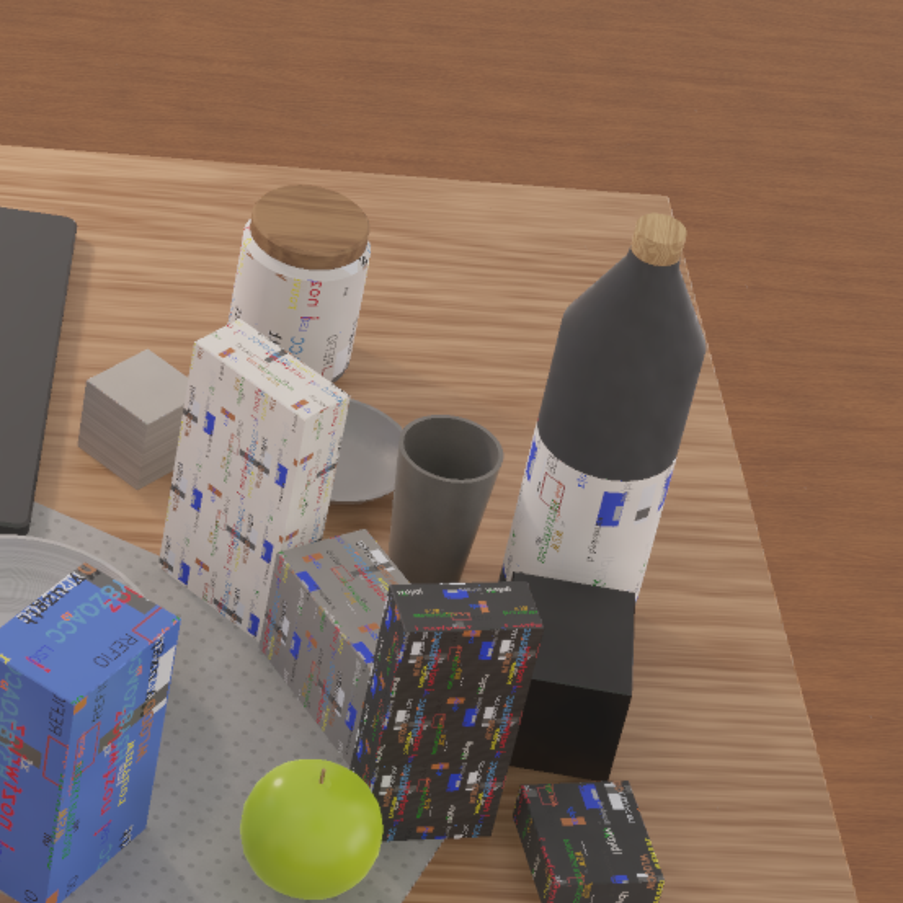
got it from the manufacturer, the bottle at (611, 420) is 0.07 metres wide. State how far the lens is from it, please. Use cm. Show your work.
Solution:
Physical size = 7.0 cm, as given
Edges: (546, 388), (685, 423)
Size in the image = √((685 − 546)² + (423 − 388)²) = 143 px
Focal length ≈ 3580 px
Distance = focal length × physical size ÷ size in the image = 3580 × 7.0 ÷ 143 = 175.2 cm
